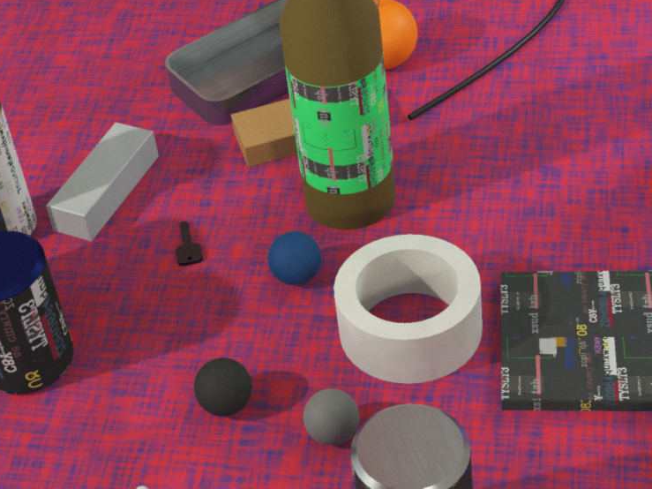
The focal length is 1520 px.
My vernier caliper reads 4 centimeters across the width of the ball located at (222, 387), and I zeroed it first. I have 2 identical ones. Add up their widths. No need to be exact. 8 centimeters
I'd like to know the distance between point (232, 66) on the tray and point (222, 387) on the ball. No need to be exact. 41 centimeters
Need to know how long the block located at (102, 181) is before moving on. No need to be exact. 12 centimeters
